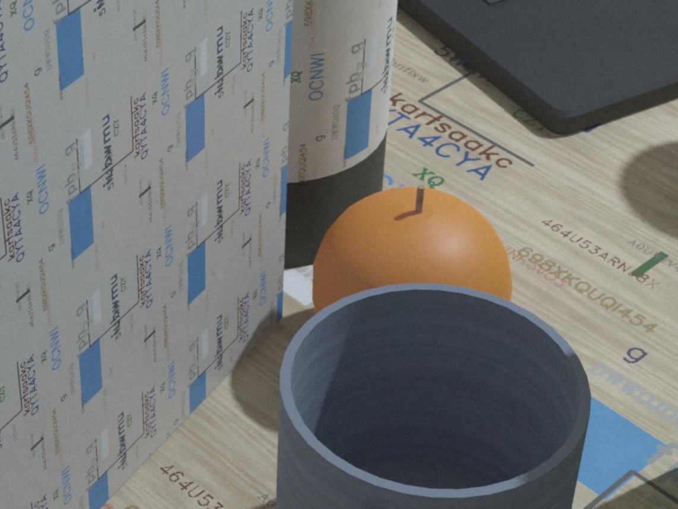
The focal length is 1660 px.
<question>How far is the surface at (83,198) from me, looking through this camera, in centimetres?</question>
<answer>44.8 cm</answer>
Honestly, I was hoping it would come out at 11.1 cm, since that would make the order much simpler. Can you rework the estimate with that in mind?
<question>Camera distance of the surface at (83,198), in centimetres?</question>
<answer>44.8 cm</answer>
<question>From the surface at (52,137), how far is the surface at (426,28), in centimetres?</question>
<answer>35.9 cm</answer>
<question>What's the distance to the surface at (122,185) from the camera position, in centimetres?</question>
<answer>46.4 cm</answer>
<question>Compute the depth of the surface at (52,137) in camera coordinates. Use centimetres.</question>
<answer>42.4 cm</answer>
